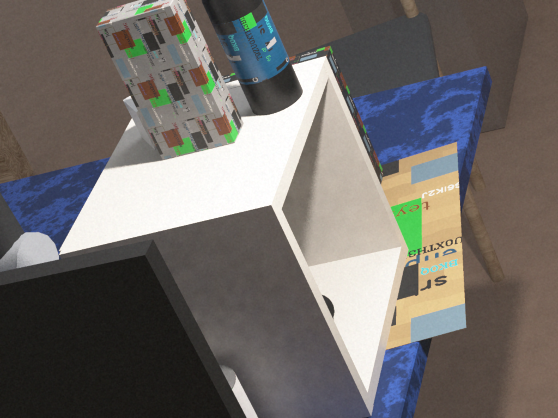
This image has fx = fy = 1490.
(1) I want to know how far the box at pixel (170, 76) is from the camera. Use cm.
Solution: about 155.1 cm
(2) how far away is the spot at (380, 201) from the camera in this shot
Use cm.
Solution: about 175.1 cm
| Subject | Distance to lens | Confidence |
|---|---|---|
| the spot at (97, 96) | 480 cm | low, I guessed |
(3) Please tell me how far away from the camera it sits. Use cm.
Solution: about 482.5 cm
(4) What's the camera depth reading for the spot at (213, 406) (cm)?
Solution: about 117.2 cm
